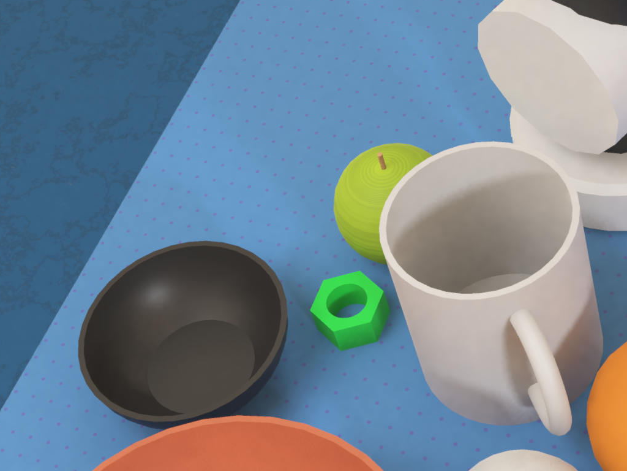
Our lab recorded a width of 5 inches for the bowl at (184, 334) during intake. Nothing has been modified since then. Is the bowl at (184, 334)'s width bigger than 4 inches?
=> Yes
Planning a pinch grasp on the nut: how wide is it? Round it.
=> 2 inches
